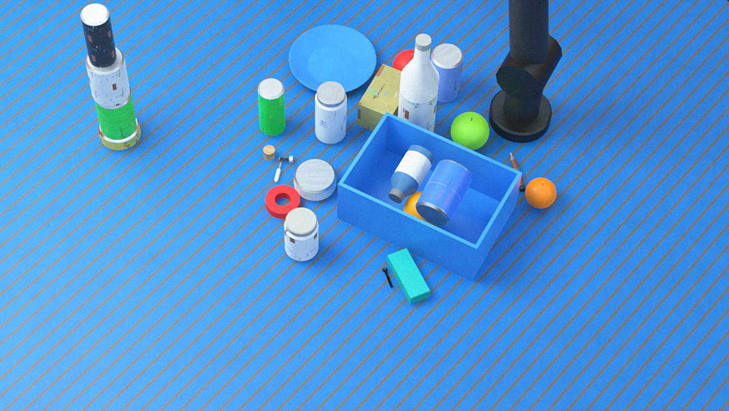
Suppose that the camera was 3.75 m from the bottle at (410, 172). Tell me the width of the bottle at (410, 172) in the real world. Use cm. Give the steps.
Depth = 375.0 cm (given)
Opposite edges: (397, 167), (421, 182)
Size in pixels = sqrt((421 - 397)^2 + (182 - 167)^2) = 28 px
Focal length: about 1540 px
Actual size = depth * size in pixels / focal length = 375.0 * 28 / 1540 = 6.8 cm
